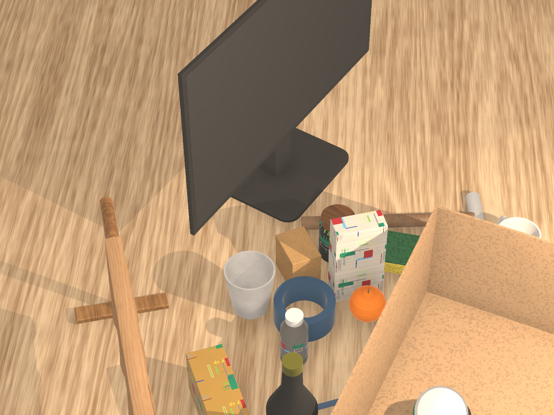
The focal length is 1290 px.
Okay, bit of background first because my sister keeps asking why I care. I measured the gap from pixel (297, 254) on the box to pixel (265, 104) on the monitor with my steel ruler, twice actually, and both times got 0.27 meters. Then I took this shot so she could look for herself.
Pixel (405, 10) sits 2.82 meters from the camera.
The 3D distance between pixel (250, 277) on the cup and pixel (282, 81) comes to 0.35 meters.
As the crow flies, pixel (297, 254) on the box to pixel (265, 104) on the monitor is 0.27 meters.
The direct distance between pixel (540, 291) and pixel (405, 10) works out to 0.9 meters.
